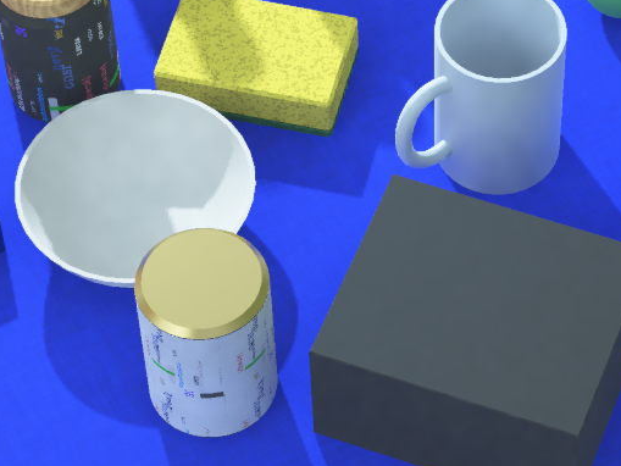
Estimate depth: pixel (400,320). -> 1.53m.
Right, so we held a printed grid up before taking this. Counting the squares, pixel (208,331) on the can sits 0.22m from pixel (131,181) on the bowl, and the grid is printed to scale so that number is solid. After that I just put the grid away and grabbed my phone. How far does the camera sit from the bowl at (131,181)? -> That's 1.73m.
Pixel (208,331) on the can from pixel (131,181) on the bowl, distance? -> I'll go with the given 0.22m.
